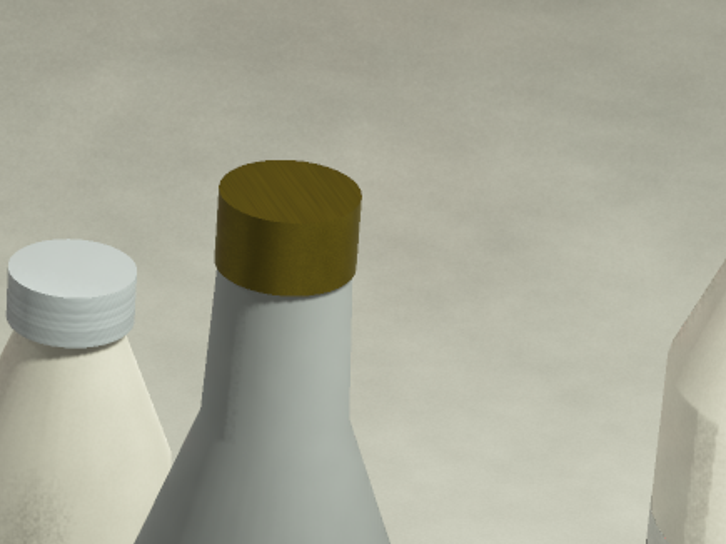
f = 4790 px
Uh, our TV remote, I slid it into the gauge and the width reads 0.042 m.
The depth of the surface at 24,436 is 1.116 m.
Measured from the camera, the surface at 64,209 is 1.504 m away.
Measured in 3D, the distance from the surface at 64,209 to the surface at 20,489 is 0.394 m.
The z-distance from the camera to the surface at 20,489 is 1.117 m.
